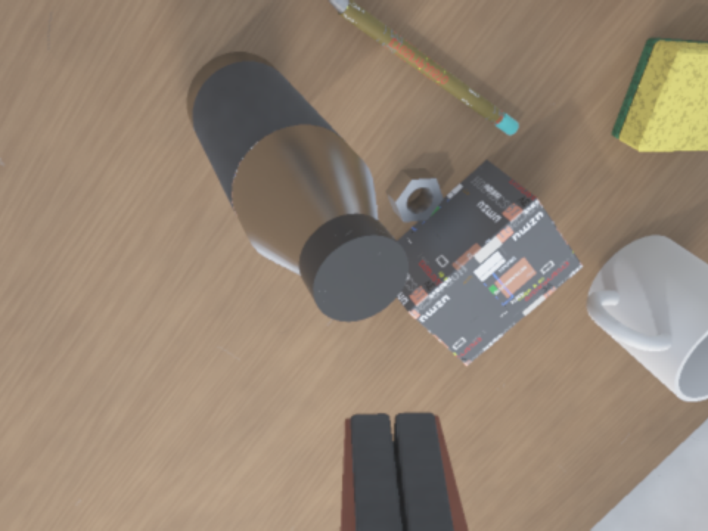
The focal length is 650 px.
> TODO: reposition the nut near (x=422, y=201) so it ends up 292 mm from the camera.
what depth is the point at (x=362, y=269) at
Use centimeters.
18.6
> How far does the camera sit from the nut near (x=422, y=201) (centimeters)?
36.8
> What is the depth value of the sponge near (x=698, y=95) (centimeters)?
37.6
